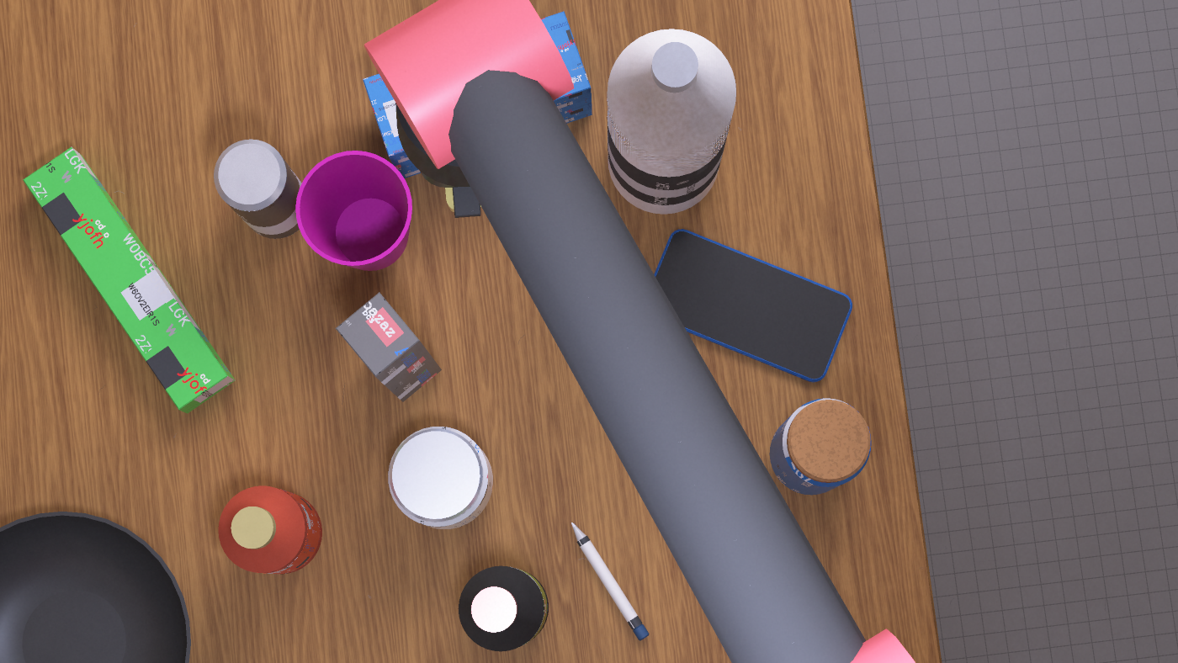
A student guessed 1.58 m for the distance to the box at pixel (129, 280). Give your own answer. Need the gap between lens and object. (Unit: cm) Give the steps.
Real span ≈ 4.8 cm
Edges: (102, 298), (154, 262)
Span in the image = sqrt((154 - 102)^2 + (298 - 262)^2) = 63 px
Focal length ≈ 2200 px
Distance from the camera = focal length * real span / span in the image = 2200 * 4.8 / 63 = 167.6 cm
